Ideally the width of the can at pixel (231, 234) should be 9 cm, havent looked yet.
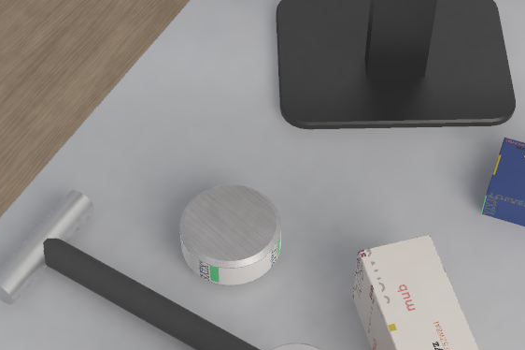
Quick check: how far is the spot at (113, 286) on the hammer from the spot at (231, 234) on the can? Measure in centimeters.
10.6

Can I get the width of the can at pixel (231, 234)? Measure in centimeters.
8.3

